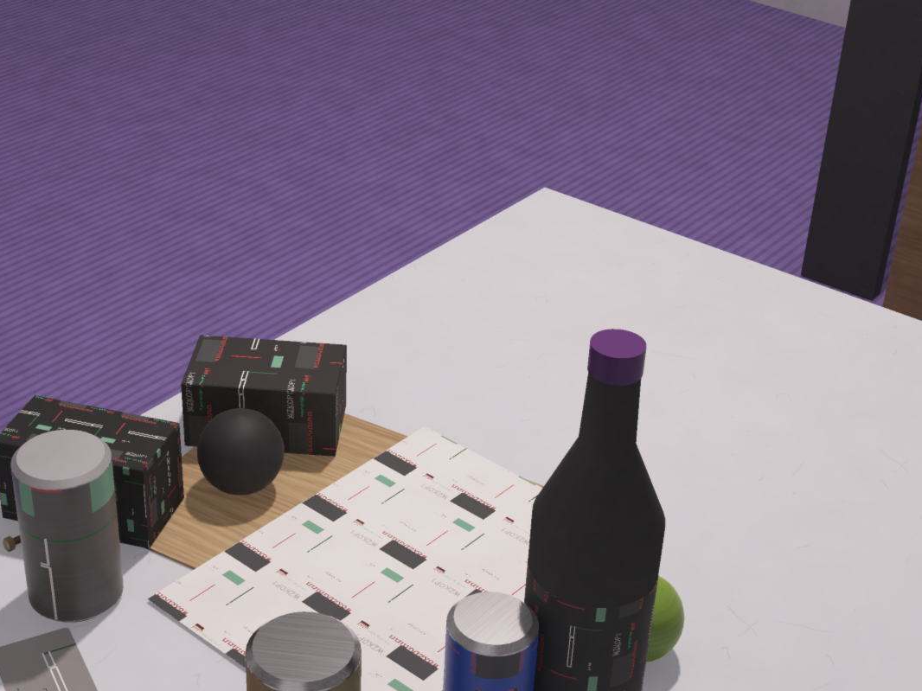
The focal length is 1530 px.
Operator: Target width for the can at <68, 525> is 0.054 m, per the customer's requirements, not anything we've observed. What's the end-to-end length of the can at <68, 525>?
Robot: It comes to about 0.133 m.
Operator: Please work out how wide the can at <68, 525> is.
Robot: About 0.064 m.
